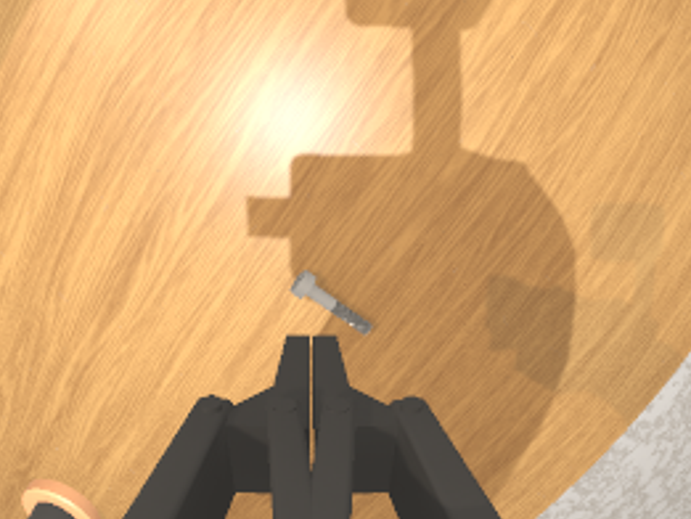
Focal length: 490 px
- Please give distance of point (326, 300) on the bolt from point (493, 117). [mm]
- approximately 170 millimetres
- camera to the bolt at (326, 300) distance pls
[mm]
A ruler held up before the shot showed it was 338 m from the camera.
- I think there's been a mix-up: it looks like 338 millimetres, not 338 m.
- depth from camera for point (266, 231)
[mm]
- approximately 333 millimetres
